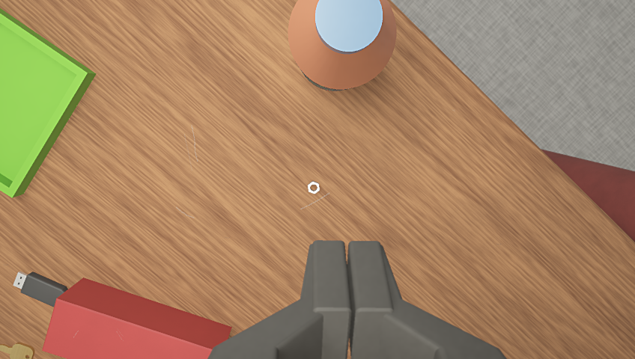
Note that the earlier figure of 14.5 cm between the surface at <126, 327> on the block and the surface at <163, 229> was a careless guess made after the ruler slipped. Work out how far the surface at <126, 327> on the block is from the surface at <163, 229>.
about 8.6 cm
